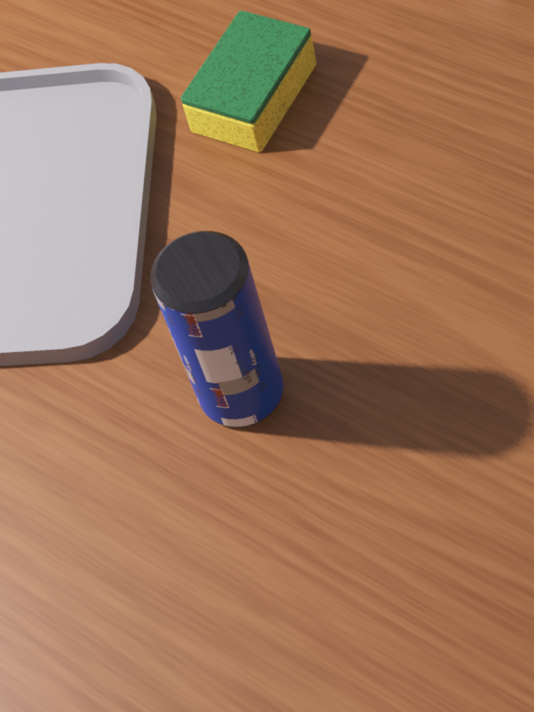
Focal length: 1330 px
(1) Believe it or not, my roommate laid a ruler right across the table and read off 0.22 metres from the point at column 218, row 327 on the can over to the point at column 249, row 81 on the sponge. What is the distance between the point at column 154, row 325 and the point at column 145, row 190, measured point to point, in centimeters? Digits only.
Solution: 8.8
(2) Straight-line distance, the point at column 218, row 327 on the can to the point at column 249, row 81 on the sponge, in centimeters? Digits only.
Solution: 22
